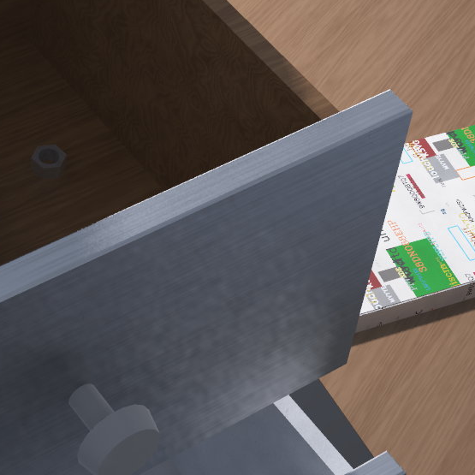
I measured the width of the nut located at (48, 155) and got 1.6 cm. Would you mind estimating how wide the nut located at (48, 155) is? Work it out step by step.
True span: about 1.6 cm (given)
There's nothing to calculate: the width is 1.6 cm.
